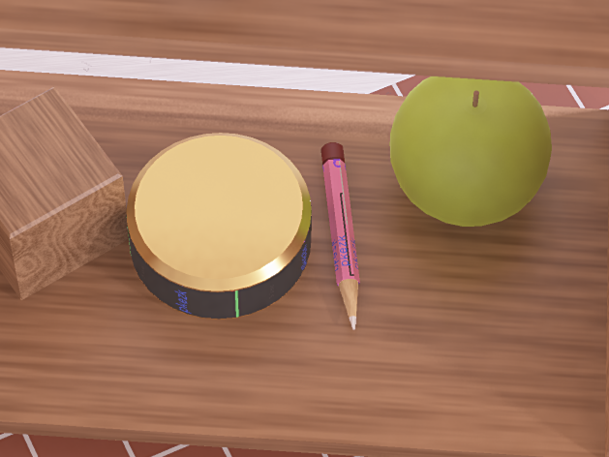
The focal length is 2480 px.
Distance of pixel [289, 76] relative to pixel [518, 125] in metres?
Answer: Roughly 0.152 metres.
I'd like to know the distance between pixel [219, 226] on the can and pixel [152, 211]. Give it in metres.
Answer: Roughly 0.032 metres.
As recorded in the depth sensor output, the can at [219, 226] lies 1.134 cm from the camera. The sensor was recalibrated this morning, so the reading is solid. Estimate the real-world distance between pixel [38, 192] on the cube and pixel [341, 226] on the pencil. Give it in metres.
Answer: Roughly 0.145 metres.
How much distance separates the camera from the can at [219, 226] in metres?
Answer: I think there's been a mix-up: it looks like 1.134 metres, not 1.134 cm.
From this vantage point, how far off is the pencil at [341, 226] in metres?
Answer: Roughly 1.163 metres.
